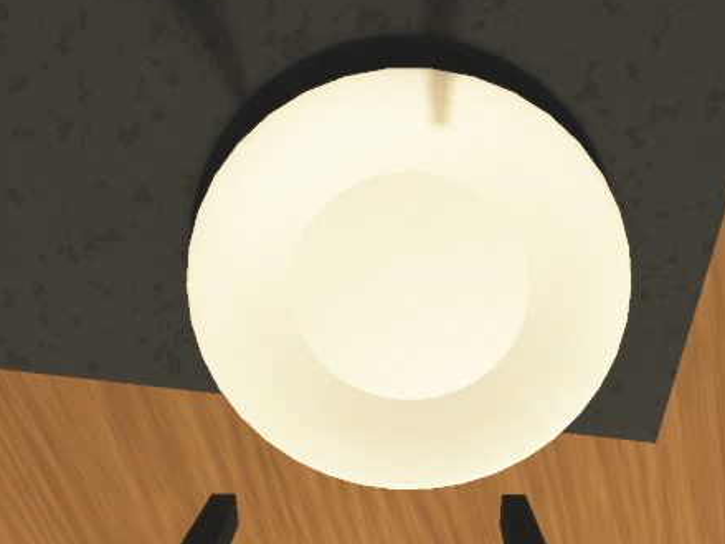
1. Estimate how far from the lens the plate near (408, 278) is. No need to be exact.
30 centimetres
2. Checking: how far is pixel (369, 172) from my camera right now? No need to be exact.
28 centimetres
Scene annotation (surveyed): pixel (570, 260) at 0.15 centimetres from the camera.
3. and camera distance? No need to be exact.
0.15 centimetres can't be right. It looks like about 28 centimetres.
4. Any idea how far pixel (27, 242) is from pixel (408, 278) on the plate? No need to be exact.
17 centimetres
